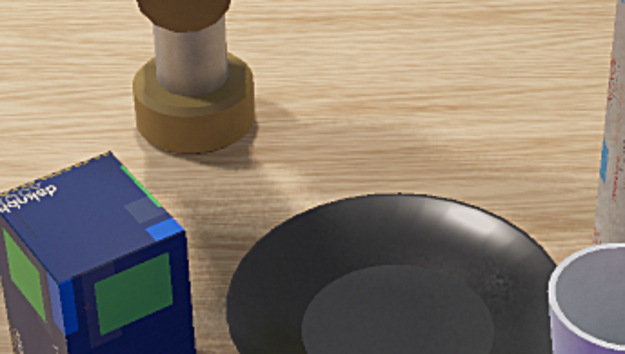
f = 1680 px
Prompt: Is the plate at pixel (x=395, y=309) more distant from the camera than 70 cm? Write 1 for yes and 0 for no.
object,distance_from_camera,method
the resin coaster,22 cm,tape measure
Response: 1

